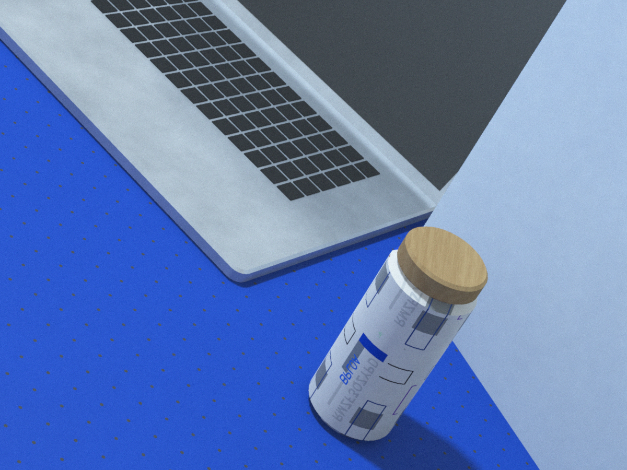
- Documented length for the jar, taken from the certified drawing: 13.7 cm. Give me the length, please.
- 13.7 cm
